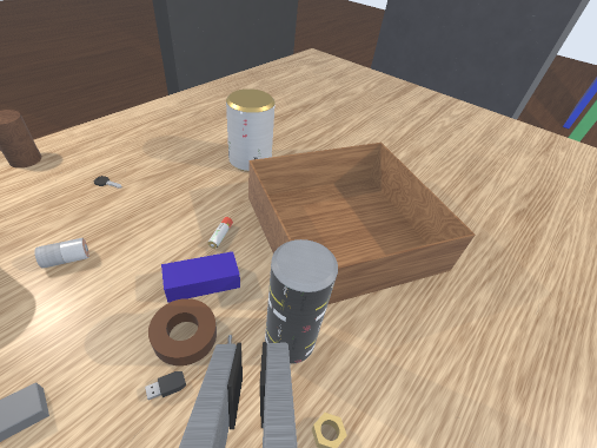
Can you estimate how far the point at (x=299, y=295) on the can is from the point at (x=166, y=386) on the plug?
0.16 m
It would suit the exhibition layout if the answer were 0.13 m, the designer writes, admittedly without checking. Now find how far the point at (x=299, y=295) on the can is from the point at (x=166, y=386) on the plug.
0.16 m
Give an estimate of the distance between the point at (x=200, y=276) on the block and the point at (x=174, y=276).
0.03 m
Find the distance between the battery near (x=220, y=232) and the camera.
0.44 m
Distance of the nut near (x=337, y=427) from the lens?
0.29 m
